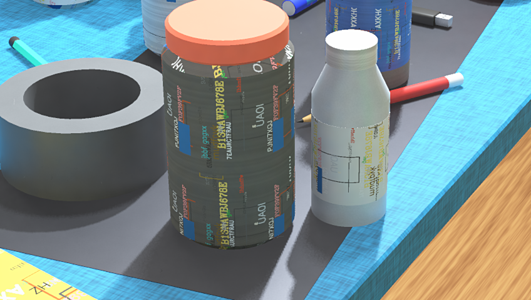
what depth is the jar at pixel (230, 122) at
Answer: ~71.1 centimeters
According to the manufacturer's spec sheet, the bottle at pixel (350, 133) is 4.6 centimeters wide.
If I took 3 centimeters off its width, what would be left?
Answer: 1.6 centimeters
